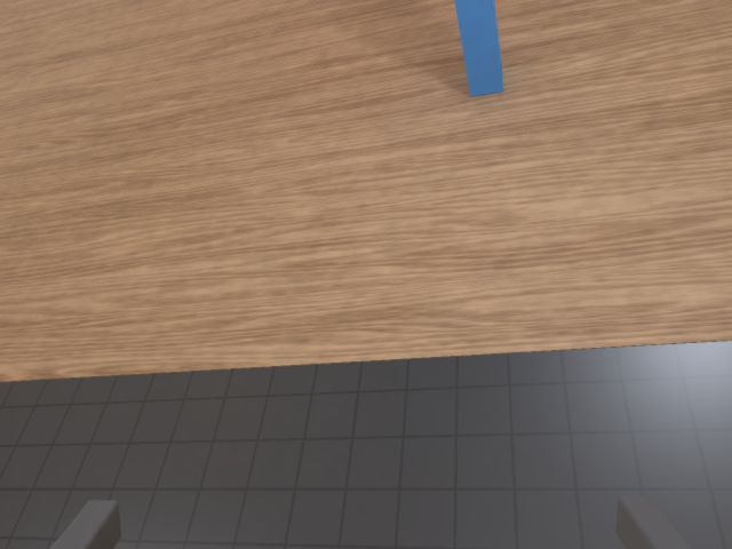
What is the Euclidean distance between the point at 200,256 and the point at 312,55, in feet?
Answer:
3.3 feet
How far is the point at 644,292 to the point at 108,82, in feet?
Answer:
7.6 feet
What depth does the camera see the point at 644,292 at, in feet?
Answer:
4.3 feet
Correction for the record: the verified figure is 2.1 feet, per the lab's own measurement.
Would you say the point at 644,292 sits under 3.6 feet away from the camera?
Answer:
yes
